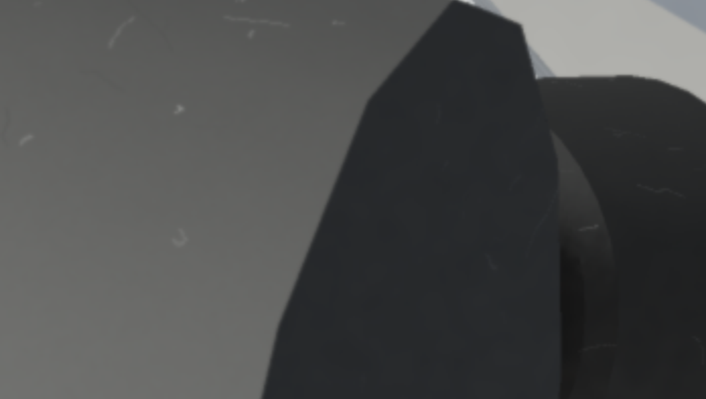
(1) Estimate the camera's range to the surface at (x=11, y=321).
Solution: 46.2 centimeters
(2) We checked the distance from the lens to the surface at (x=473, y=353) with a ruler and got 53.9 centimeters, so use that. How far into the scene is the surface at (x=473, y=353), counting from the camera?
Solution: 53.9 centimeters
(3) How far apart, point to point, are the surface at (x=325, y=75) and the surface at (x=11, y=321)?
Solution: 3.4 centimeters
